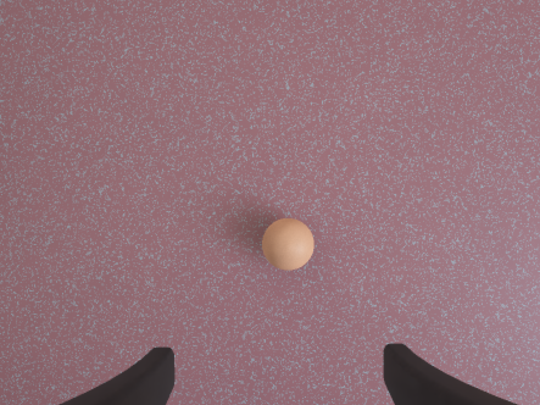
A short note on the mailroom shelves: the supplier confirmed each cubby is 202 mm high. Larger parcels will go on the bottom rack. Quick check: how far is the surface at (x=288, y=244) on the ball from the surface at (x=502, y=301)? 186 mm.
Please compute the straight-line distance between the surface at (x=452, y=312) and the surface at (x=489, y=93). 180 mm.
